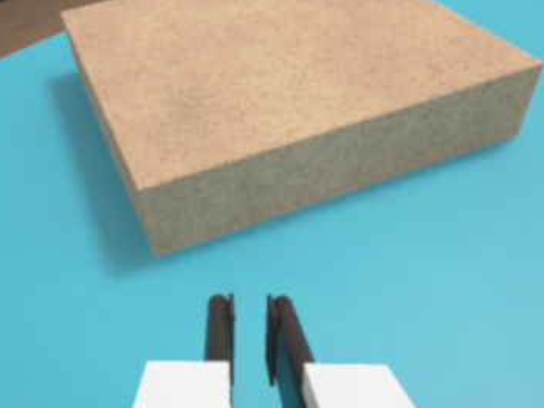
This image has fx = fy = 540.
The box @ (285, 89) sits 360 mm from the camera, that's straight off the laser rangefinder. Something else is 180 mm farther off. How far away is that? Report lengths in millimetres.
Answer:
540 mm
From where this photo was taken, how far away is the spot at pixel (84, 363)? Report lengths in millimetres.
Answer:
272 mm
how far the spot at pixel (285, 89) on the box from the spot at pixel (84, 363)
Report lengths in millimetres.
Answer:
210 mm
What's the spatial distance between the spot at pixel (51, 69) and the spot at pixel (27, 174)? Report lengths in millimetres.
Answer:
164 mm
